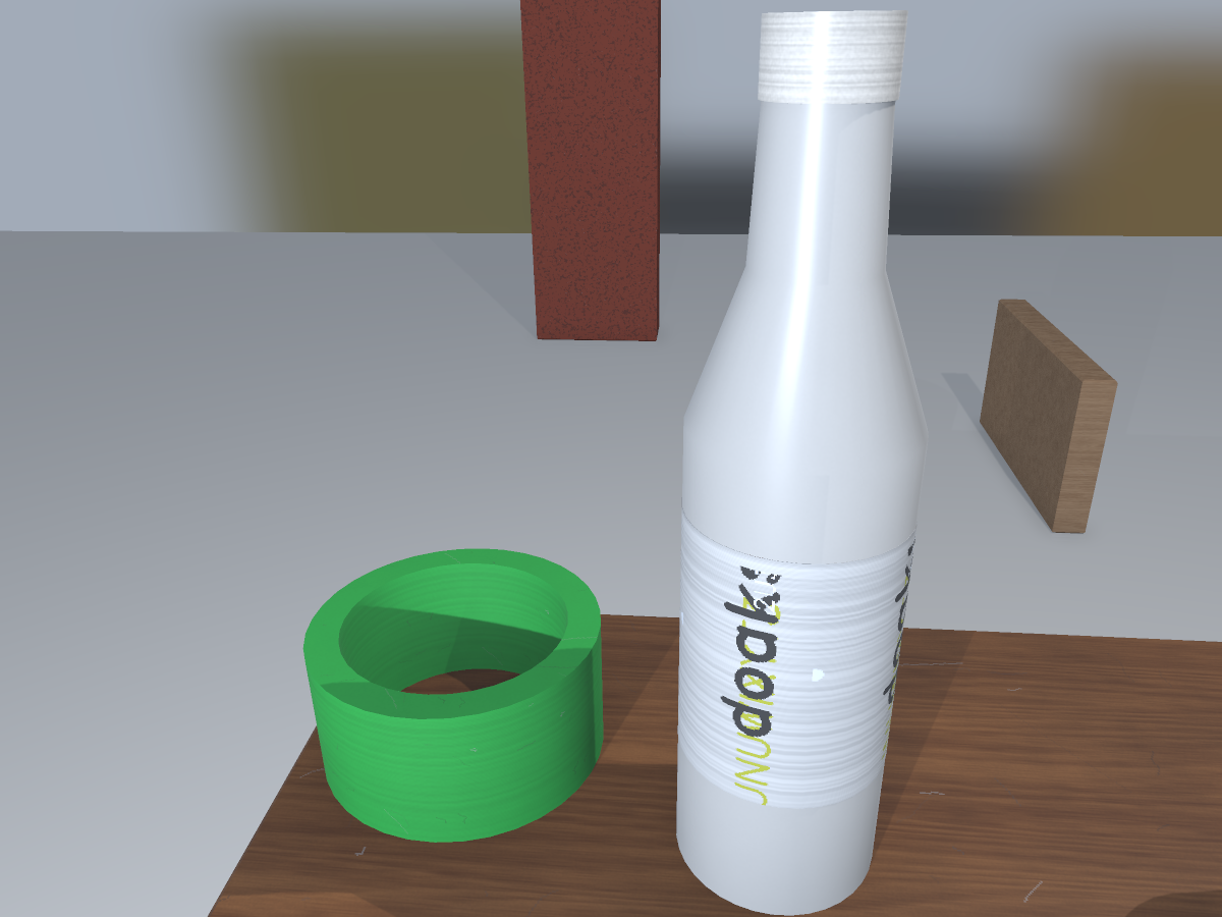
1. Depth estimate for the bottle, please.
around 212 millimetres
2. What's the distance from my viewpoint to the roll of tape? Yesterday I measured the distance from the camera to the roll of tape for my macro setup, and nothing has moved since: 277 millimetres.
277 millimetres
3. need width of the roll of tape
around 91 millimetres
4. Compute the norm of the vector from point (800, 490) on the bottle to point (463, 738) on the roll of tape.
around 131 millimetres
